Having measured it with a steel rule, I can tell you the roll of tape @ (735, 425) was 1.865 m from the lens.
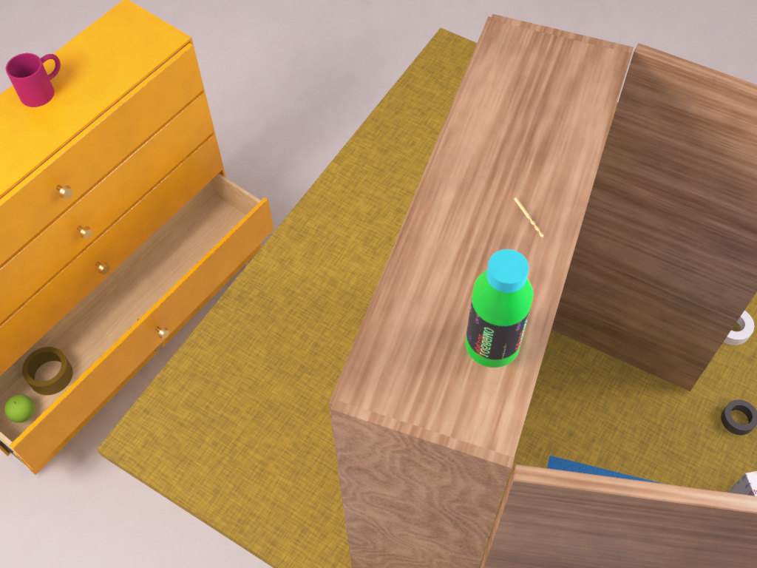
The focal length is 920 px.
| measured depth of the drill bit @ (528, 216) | 1.154 m |
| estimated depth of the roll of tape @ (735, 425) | 1.865 m |
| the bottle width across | 0.061 m |
